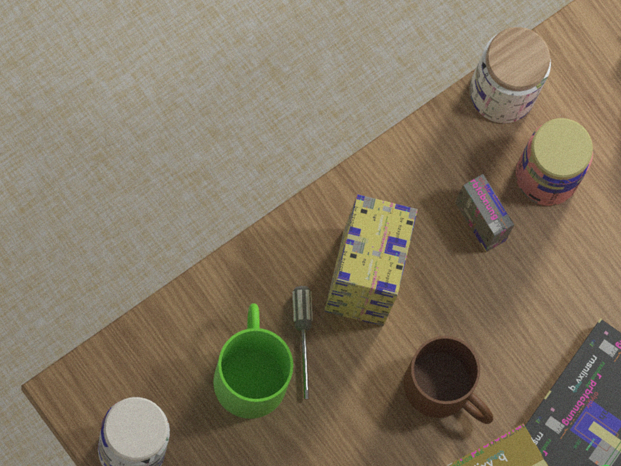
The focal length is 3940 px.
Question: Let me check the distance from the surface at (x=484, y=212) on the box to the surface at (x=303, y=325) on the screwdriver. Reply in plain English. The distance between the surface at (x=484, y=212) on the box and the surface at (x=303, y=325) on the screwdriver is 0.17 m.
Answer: Straight line: 0.17 m.

